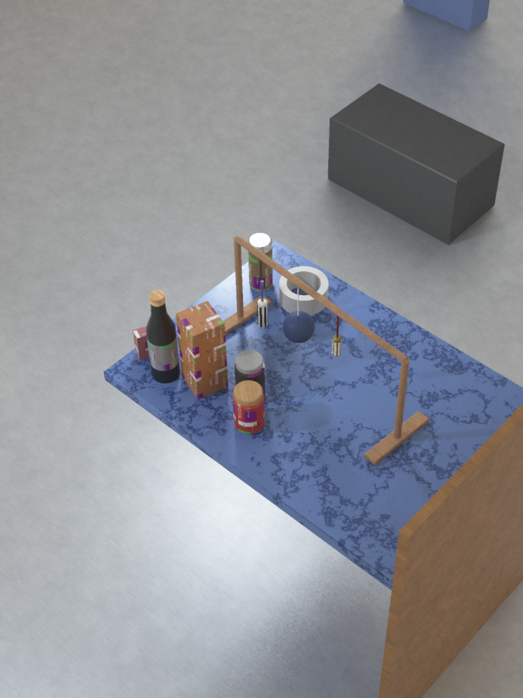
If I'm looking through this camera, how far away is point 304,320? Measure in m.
2.36 metres.
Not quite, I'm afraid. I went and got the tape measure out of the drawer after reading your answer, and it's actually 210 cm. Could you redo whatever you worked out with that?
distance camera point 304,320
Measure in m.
2.1 metres.
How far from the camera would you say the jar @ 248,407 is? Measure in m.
2.03 metres.
